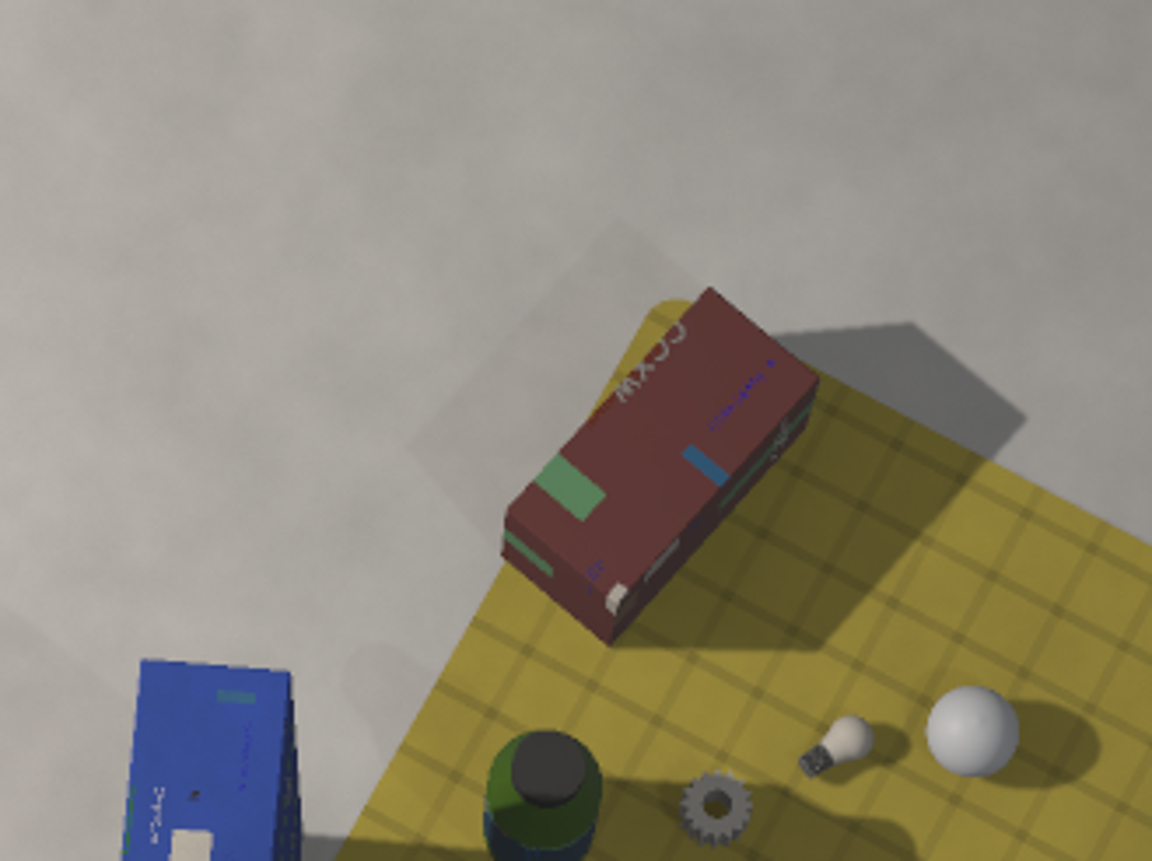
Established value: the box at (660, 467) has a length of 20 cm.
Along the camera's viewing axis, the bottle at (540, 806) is 275 cm out.
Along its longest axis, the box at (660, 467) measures 20 cm.
